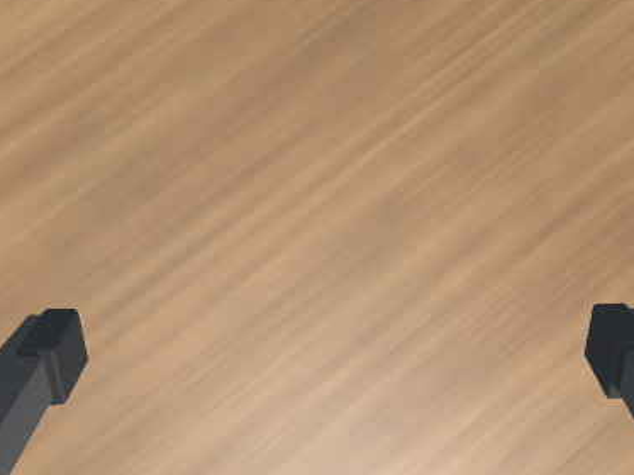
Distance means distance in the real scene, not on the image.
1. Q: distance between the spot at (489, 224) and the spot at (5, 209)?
15.1 cm
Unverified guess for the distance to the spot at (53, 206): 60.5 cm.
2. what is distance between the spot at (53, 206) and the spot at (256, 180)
5.7 cm
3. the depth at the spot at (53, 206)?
19.4 cm
